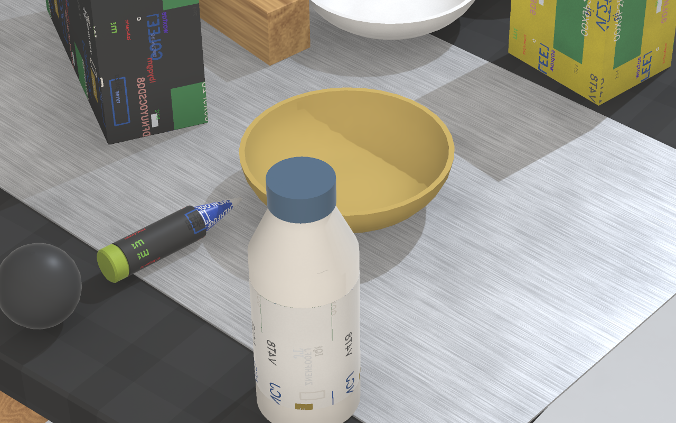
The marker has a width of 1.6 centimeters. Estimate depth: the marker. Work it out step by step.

Physical size = 1.6 cm (as stated)
Edges: (163, 218), (178, 249)
Size in the image = √((178 − 163)² + (249 − 218)²) = 34 px
Focal length ≈ 1690 px
Distance = focal length × physical size / size in the image = 1690 × 1.6 / 34 = 79.5 cm
